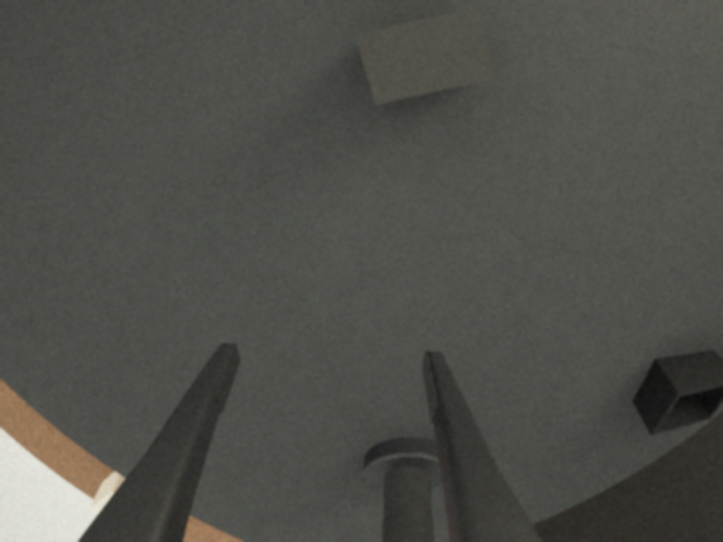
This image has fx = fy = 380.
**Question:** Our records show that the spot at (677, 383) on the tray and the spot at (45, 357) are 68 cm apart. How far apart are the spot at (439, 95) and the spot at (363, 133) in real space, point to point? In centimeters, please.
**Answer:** 5 cm

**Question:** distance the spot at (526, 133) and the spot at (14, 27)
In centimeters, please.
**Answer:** I get 39 cm.

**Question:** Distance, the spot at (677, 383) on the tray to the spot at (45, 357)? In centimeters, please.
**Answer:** You said it's 68 cm.

